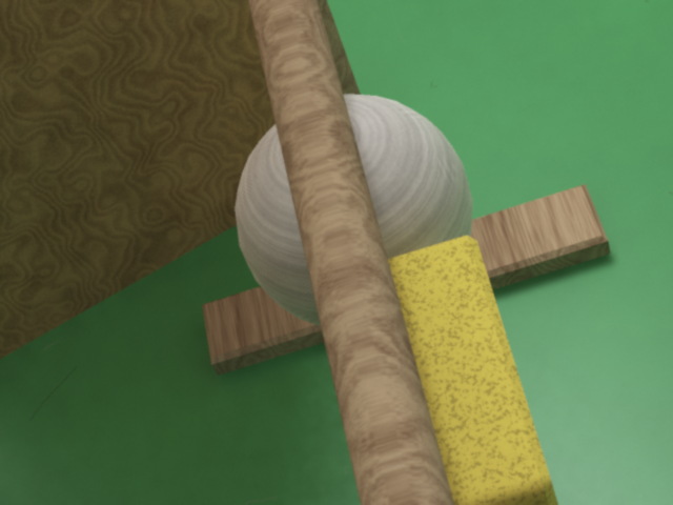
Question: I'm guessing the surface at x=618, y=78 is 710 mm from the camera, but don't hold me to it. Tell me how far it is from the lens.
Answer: 613 mm

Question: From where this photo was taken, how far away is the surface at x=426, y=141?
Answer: 390 mm

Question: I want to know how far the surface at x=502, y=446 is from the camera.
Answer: 320 mm

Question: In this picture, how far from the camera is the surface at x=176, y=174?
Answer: 584 mm

